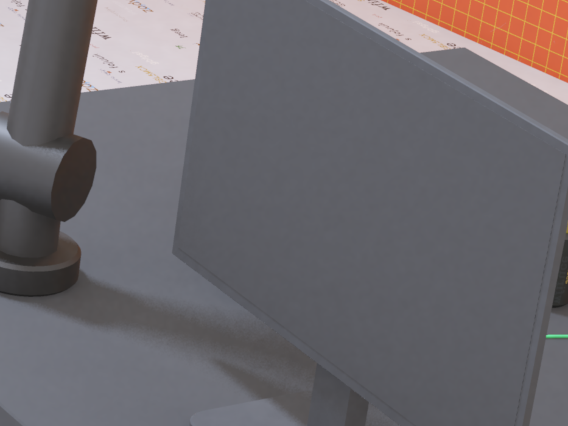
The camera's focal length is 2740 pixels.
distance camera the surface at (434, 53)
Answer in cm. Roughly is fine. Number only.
373
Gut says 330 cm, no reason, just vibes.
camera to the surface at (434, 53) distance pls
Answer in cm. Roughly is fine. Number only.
373
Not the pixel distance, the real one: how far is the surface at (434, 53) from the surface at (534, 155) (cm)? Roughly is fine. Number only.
146
